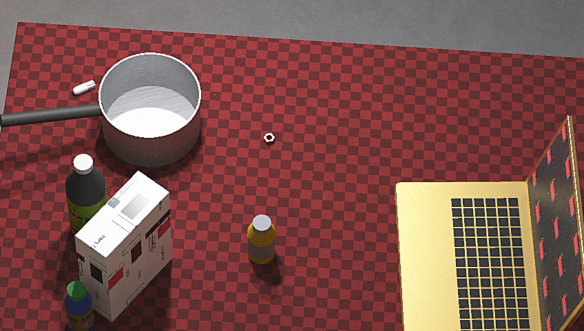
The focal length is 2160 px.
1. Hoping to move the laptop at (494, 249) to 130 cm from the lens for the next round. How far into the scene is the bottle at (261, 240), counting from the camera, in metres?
3.47 m
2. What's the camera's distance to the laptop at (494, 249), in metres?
3.54 m
